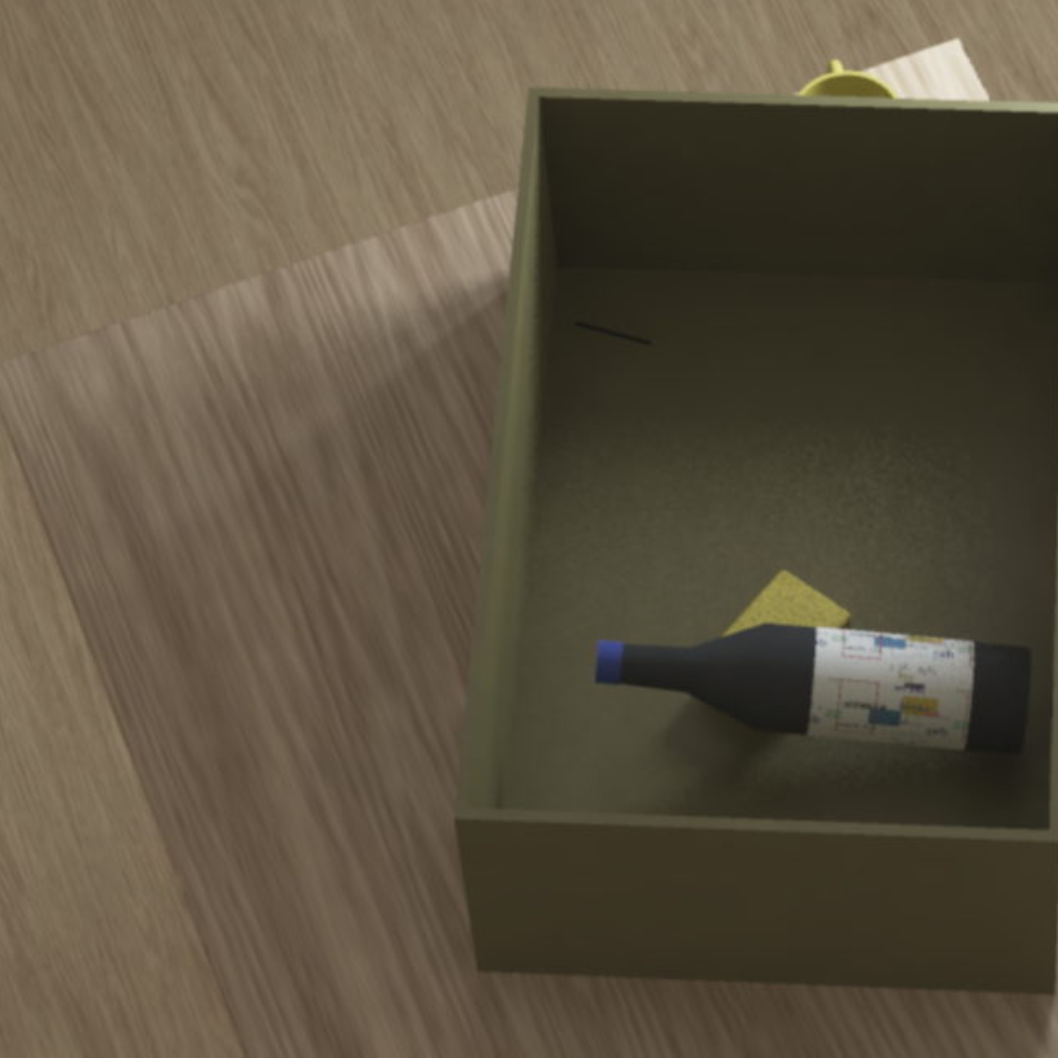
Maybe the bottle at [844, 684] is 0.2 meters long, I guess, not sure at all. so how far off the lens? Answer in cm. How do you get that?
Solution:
Physical size ≈ 30.0 cm
Edges: (598, 662), (1028, 701)
Size in pixels = sqrt((1028 - 598)^2 + (701 - 662)^2) = 432 px
Focal length ≈ 5290 px
Distance = focal length * physical size / size in pixels = 5290 * 30.0 / 432 = 367.4 cm
